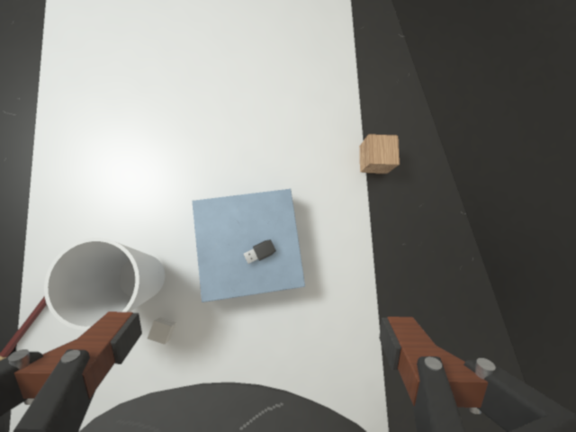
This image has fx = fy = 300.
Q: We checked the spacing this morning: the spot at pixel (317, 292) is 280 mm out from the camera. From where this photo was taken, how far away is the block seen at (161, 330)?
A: about 251 mm
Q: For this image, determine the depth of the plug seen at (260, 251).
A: about 246 mm
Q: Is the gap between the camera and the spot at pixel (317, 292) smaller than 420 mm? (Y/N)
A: Y
